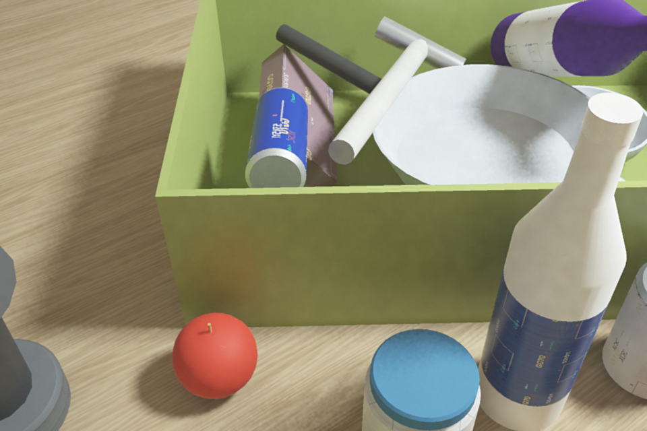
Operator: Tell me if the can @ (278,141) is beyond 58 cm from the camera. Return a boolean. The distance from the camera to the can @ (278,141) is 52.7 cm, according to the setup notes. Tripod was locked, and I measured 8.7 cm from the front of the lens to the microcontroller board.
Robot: false
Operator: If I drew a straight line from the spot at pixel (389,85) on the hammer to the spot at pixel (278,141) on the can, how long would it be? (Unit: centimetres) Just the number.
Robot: 14.8
